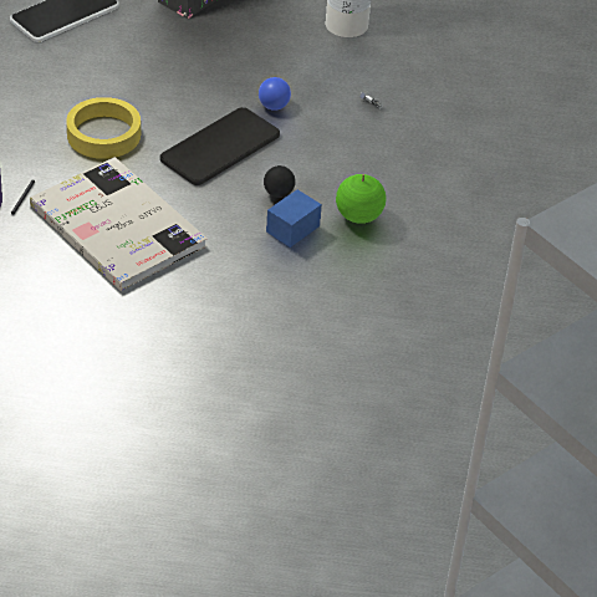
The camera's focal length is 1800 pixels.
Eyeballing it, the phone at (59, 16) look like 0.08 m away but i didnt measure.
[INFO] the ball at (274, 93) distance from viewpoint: 2.35 m.
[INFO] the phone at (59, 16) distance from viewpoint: 2.5 m.
